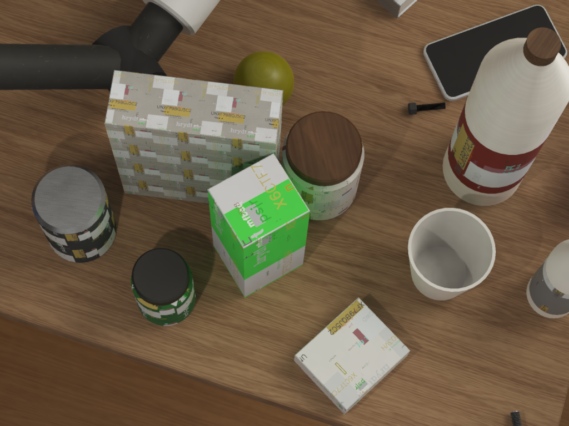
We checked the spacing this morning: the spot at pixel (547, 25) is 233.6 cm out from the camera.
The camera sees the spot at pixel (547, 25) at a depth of 233.6 cm.
